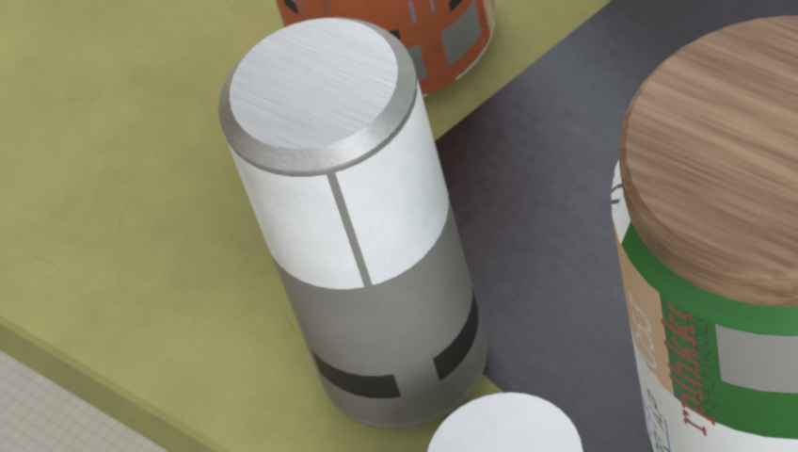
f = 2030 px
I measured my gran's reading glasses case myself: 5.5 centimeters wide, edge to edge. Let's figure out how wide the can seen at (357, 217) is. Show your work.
Distance from the camera ≈ 56.2 cm
Edge pixels: (268, 248), (449, 200)
Apparent size = √((449 - 268)² + (248 - 200)²) = 187 px
Physical size = distance from the camera · apparent size / focal length = 56.2 · 187 / 2030 = 5.2 cm
